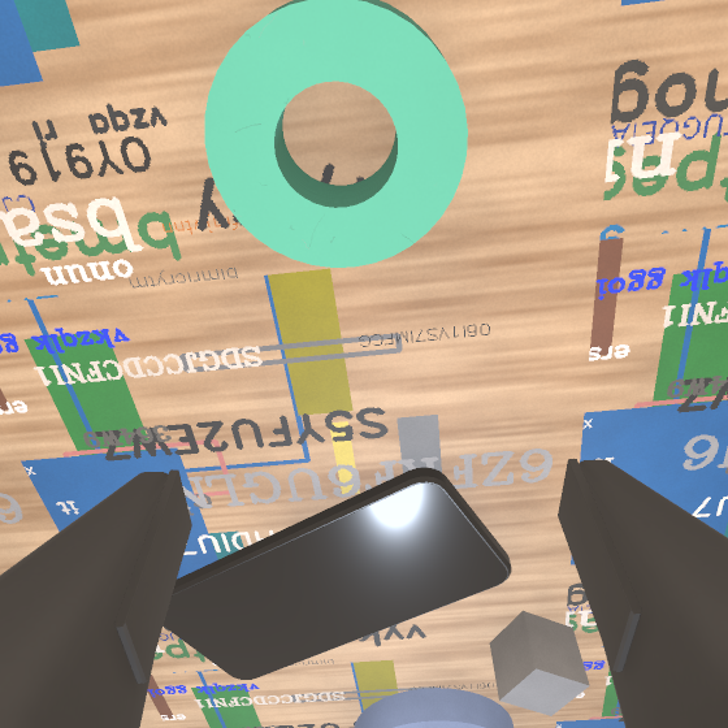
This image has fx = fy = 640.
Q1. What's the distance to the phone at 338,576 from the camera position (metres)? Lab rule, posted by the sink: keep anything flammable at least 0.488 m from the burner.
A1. 0.277 m

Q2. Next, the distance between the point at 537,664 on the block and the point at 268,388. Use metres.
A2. 0.171 m

